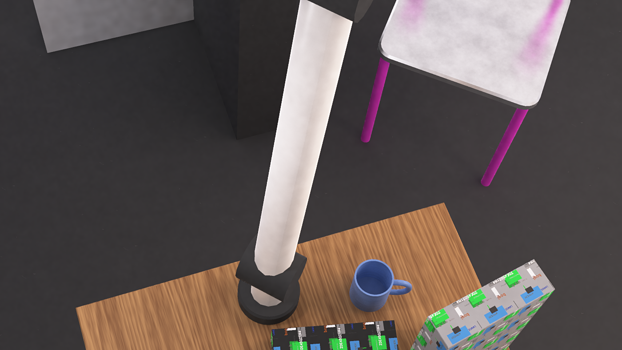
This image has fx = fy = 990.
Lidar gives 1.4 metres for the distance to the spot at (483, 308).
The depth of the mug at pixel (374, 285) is 1.7 metres.
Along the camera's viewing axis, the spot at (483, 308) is 1.4 metres out.
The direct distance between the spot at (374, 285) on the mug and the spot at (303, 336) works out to 0.2 metres.
